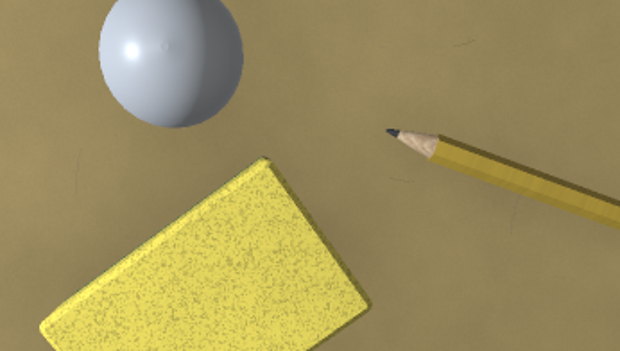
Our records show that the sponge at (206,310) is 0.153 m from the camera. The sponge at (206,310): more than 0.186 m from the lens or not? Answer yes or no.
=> no
